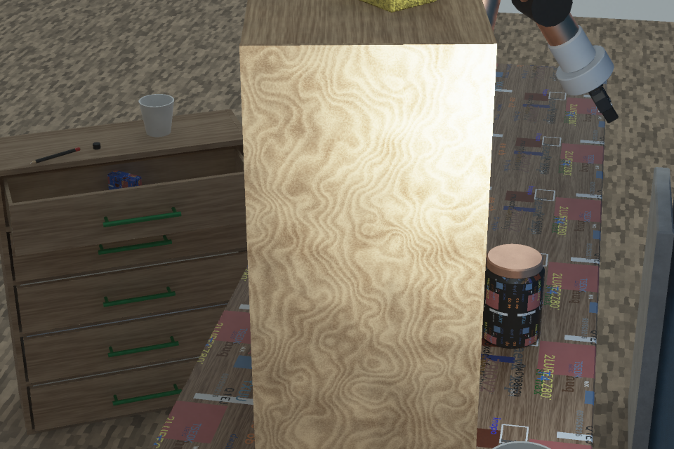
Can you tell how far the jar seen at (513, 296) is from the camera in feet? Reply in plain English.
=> Measured from the camera, the jar seen at (513, 296) is 6 ft away.
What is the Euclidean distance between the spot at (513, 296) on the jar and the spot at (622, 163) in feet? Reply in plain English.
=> The Euclidean distance from the spot at (513, 296) on the jar to the spot at (622, 163) measures 9.3 ft.
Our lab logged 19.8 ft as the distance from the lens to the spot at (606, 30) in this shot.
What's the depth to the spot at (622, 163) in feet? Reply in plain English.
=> The spot at (622, 163) has a depth from the camera of 15.5 ft.
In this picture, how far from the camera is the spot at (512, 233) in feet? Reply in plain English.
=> Along the camera's viewing axis, the spot at (512, 233) is 7.5 ft out.
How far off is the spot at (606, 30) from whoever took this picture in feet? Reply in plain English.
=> The range from the camera to the spot at (606, 30) is 19.8 ft.
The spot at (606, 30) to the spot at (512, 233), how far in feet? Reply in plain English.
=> The spot at (606, 30) and the spot at (512, 233) are 13 ft apart.
